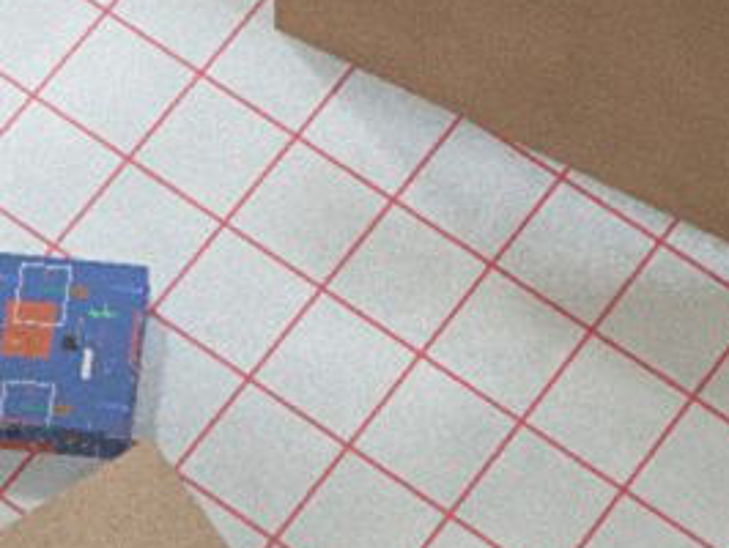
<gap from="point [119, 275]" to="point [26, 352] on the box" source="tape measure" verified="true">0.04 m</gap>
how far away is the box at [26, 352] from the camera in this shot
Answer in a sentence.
The camera is 1.32 m from the box at [26, 352].
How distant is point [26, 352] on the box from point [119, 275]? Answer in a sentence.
You said it's 0.04 m.
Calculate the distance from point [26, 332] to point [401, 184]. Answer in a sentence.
It comes to 0.14 m.
